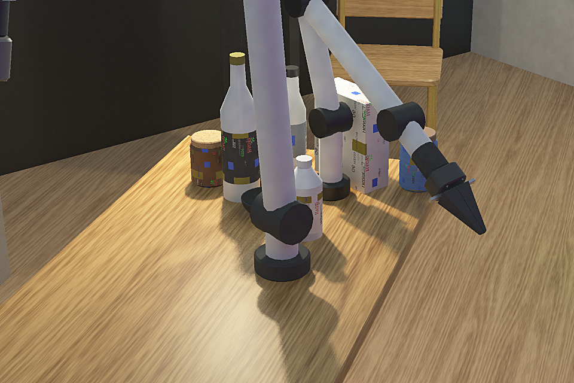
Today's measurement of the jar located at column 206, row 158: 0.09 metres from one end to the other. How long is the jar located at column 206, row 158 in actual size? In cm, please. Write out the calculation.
Physical size ≈ 9.0 cm, as given
Answer: 9.0 cm
